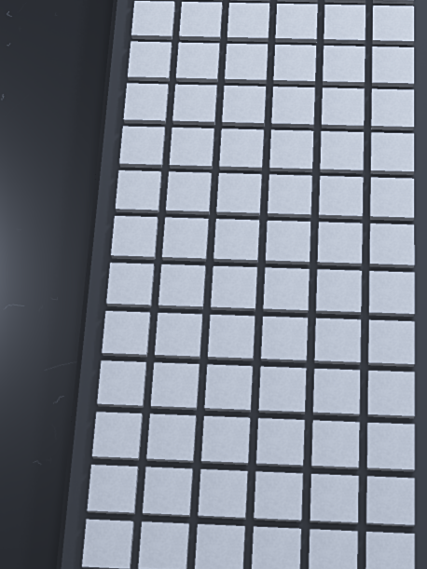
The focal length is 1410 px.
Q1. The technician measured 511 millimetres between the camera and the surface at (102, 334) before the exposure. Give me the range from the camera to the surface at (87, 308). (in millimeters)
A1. 515 mm

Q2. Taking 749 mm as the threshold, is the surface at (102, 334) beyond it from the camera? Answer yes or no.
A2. No

